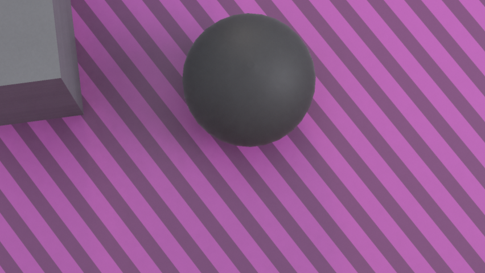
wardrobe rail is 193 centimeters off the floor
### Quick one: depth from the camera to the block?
The range from the camera to the block is 32 centimeters.

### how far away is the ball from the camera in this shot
Measured from the camera, the ball is 33 centimeters away.

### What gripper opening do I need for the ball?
The true width of the ball is 4 centimeters.

